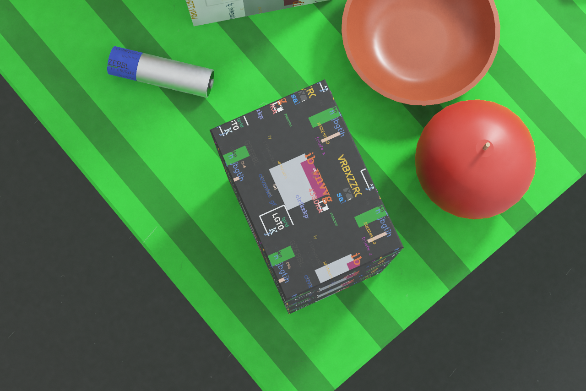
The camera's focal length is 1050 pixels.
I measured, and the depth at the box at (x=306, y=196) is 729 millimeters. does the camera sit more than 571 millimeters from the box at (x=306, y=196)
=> yes
